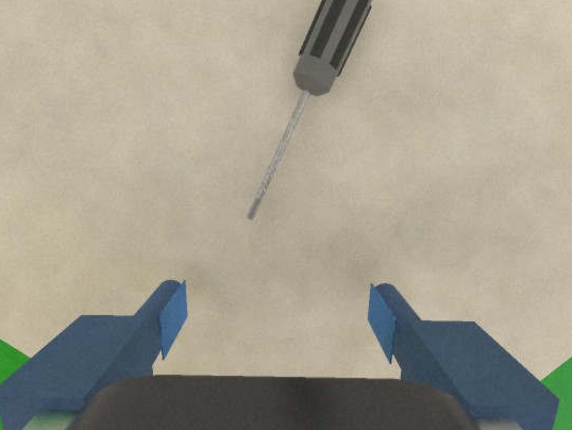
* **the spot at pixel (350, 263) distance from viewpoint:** 0.142 metres
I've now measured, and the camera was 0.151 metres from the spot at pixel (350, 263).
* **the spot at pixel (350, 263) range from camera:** 0.151 metres
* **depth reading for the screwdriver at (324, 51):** 0.109 metres
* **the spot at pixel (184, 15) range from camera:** 0.119 metres
